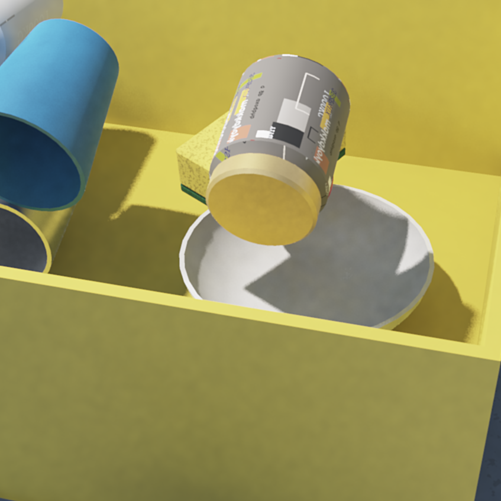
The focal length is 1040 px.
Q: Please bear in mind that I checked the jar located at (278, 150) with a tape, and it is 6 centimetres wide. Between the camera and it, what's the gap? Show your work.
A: Actual span ≈ 6.0 cm (your figure)
Endpoints: (222, 131), (334, 168)
Span in the image = √((334 − 222)² + (168 − 131)²) = 118 px
Distance = focal length × actual span / span in the image = 1040 × 6.0 / 118 = 52.9 cm
